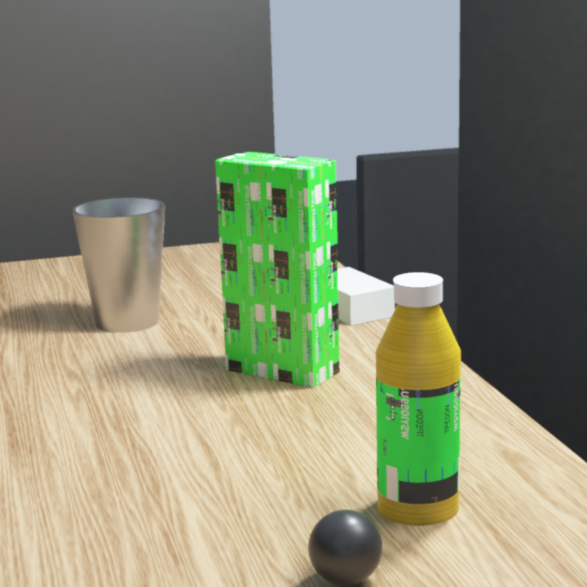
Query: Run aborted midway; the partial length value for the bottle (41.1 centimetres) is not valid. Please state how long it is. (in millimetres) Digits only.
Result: 159
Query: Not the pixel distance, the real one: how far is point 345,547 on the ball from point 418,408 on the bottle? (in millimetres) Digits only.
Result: 107
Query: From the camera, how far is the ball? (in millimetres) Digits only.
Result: 678
